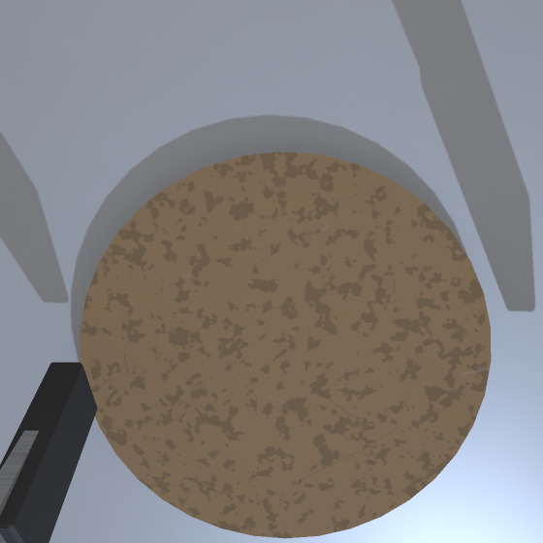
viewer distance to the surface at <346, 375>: 12 cm
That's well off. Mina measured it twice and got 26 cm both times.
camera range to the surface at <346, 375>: 26 cm
